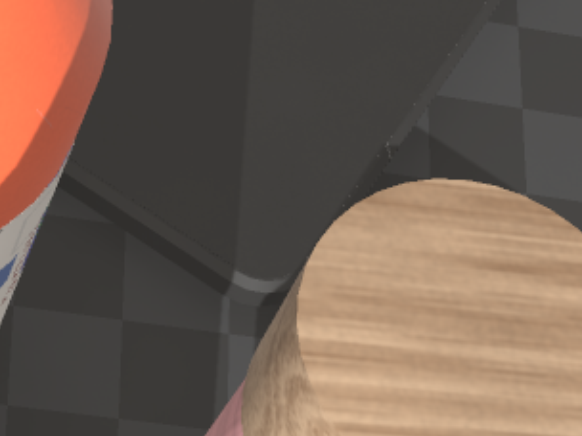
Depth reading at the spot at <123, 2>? 50.8 centimetres
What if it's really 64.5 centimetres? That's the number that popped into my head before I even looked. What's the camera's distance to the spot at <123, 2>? 50.8 centimetres
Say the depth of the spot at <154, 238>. 48.9 centimetres
